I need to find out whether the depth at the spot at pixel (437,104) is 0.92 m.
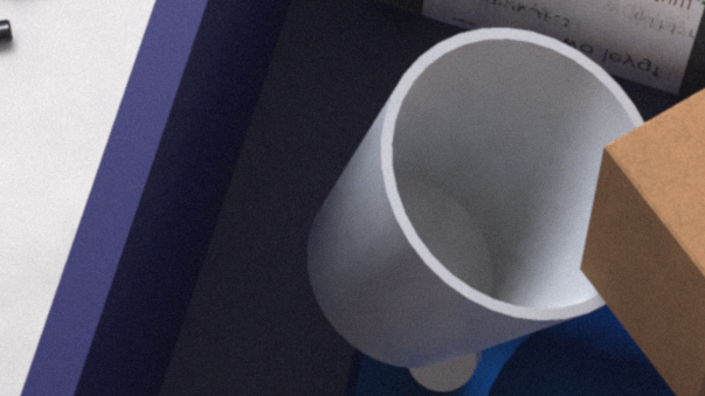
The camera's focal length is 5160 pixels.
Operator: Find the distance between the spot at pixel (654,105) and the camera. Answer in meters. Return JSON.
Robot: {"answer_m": 1.47}
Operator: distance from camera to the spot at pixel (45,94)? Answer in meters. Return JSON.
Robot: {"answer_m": 1.48}
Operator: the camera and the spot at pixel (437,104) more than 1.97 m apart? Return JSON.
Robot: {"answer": false}
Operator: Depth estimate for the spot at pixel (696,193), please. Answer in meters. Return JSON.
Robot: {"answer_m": 1.25}
